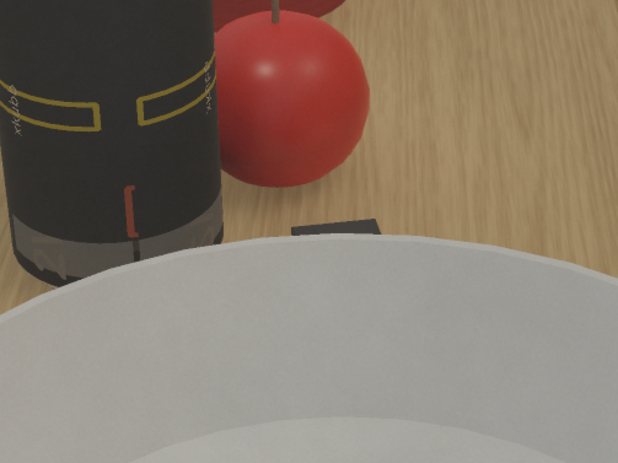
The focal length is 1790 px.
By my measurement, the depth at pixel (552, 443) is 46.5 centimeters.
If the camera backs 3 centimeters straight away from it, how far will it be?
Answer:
49.5 centimeters.
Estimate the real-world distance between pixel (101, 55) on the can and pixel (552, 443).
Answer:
16 centimeters.
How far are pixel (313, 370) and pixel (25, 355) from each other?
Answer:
7.9 centimeters.
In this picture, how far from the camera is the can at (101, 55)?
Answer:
48.9 centimeters.
